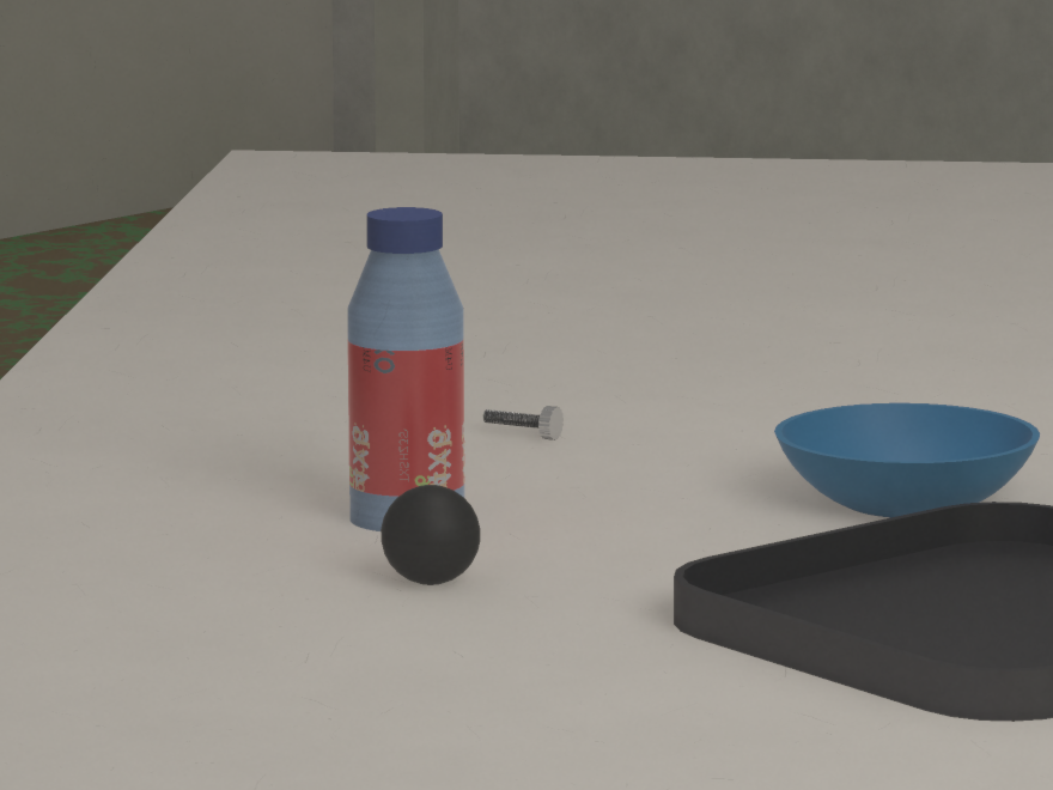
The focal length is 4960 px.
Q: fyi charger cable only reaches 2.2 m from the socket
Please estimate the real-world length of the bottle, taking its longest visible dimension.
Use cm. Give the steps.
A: Depth ≈ 195.5 cm
Edges: (404, 207), (407, 489)
Size in the image = √((407 − 404)² + (489 − 207)²) = 282 px
Real size = depth × size in the image / focal length = 195.5 × 282 / 4960 = 11.1 cm
